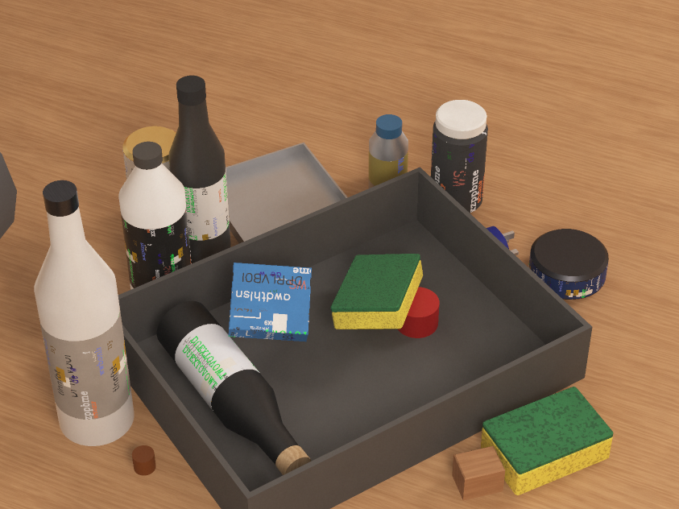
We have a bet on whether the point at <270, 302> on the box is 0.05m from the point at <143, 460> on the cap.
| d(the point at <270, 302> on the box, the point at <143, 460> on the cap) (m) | 0.2 |
